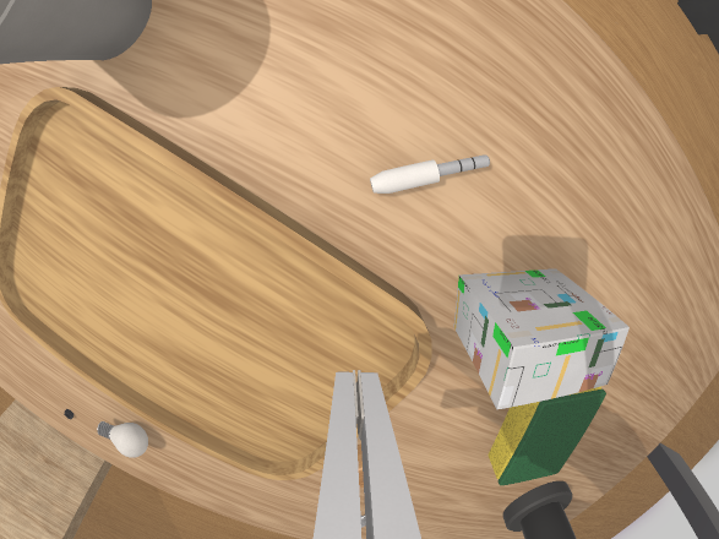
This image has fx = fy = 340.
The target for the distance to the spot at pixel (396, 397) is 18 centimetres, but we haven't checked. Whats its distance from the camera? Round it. 21 centimetres.
